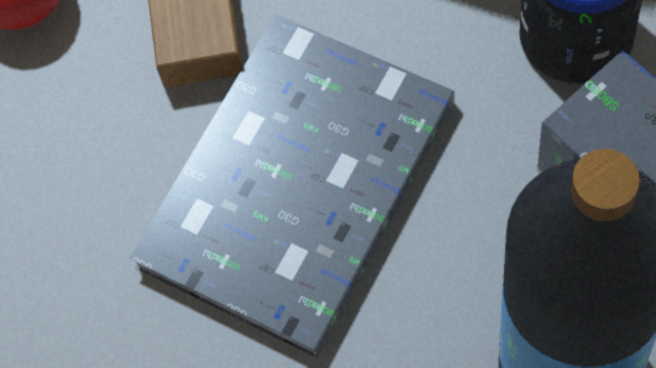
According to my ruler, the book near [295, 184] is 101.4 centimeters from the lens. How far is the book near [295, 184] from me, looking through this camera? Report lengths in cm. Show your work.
Depth ≈ 101.4 cm (your figure)
No estimate is needed, so the answer is 101.4 cm.
